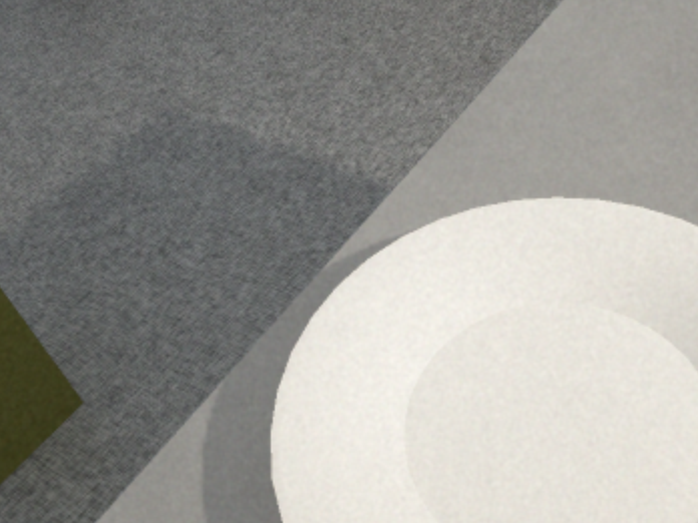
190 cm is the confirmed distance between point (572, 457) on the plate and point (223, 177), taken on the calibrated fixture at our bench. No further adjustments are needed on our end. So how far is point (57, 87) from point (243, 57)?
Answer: ~54.6 cm
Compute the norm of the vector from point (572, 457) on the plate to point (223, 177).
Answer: 190 cm
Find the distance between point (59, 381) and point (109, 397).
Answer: ~10.9 cm
